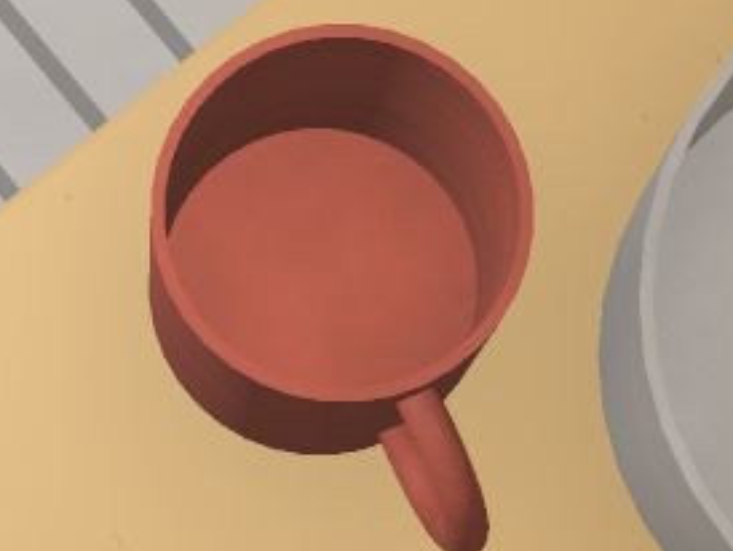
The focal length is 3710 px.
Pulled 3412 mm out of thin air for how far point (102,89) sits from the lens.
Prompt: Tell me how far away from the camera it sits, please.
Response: That's 1559 mm.

